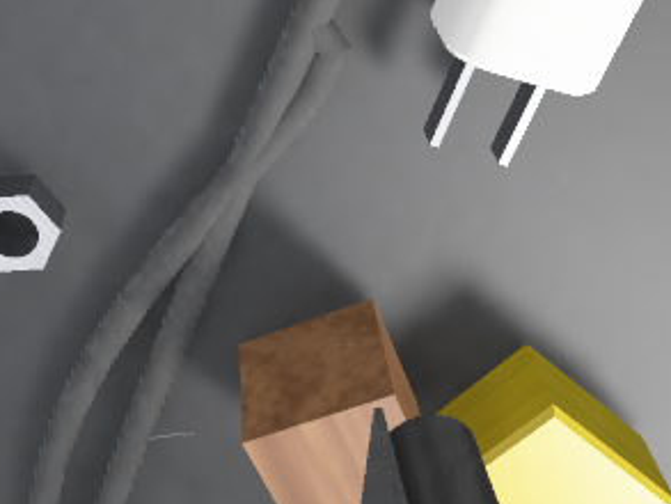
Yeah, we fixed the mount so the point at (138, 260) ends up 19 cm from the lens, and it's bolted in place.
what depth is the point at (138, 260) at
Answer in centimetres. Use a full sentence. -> The camera sees the point at (138, 260) at a depth of 19 cm.
